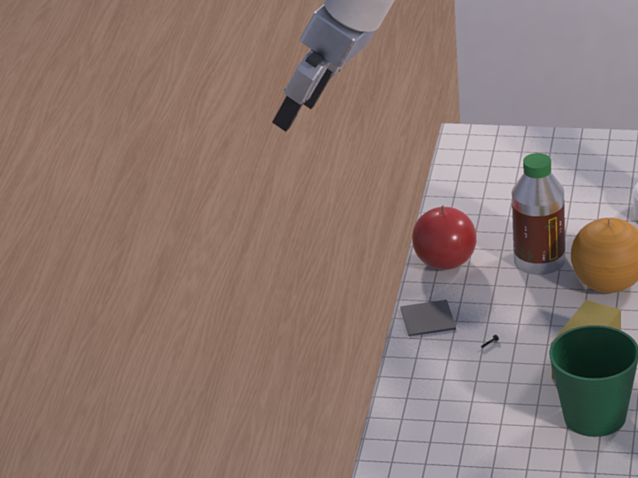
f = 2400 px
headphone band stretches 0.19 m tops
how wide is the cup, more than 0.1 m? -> no
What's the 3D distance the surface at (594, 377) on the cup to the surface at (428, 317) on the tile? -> 0.22 m
